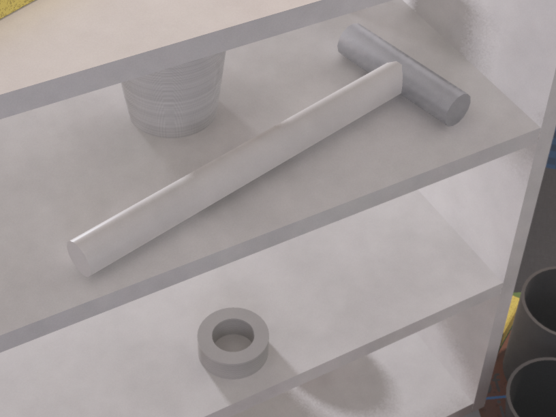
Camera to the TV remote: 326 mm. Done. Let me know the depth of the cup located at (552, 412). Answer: Looks like 1001 mm.
